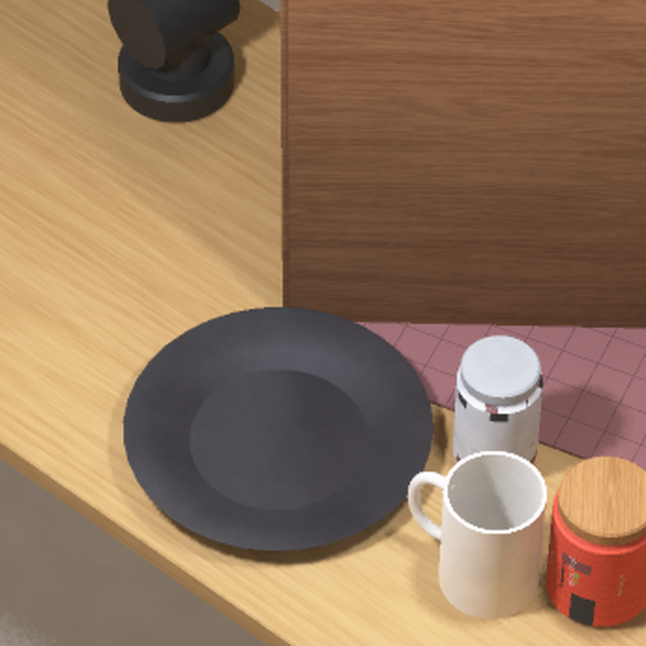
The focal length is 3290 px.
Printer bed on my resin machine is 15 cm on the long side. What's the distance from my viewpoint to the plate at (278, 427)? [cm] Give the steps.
True span ~ 25.5 cm
Opposite edges: (124, 428), (431, 428)
Span in the image = 431 - 124 = 307 px
Distance from the camera = focal length * true span / span in the image = 3290 * 25.5 / 307 = 273.3 cm
